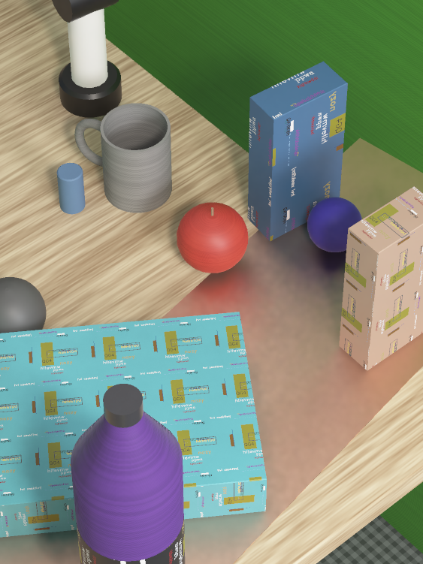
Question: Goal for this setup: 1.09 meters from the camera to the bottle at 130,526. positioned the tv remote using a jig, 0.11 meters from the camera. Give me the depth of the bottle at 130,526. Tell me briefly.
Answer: Looks like 1.47 meters.

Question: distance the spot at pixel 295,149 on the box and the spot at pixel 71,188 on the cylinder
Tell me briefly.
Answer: About 0.24 meters.

